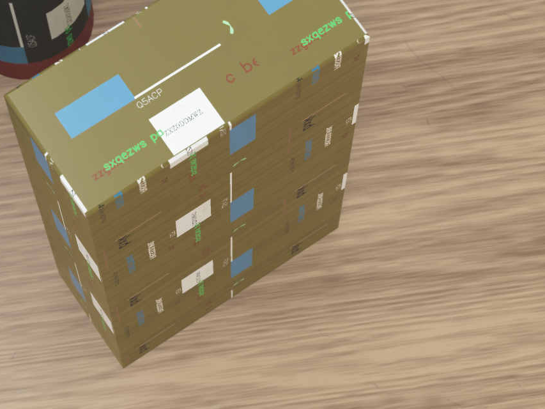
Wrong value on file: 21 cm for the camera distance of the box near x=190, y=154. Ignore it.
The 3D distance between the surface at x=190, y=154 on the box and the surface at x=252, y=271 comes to 15 cm.
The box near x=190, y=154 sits 50 cm from the camera.
